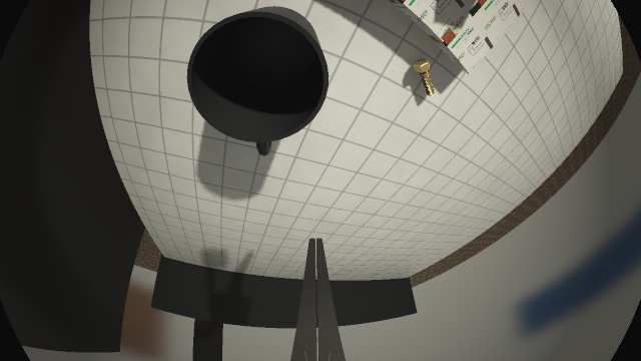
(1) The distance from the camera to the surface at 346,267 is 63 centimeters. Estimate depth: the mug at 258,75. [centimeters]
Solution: 18.4 centimeters.
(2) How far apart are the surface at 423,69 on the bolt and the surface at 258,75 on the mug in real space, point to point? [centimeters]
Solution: 16.3 centimeters.
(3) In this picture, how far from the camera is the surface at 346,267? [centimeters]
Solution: 63 centimeters.
